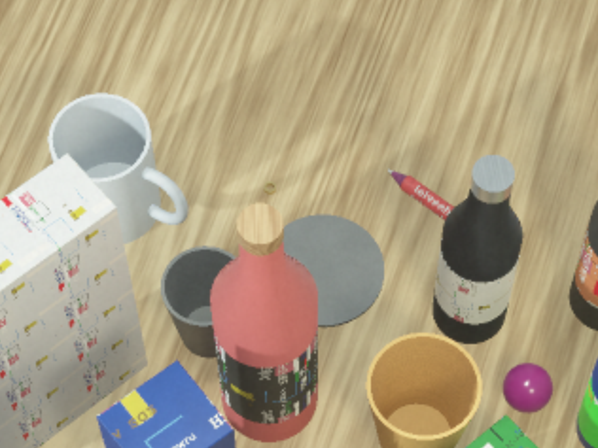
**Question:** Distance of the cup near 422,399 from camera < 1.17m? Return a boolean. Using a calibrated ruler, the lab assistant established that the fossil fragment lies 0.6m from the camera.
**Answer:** False

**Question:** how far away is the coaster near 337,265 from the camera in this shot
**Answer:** Around 1.56m

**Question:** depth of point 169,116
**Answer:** Around 1.63m

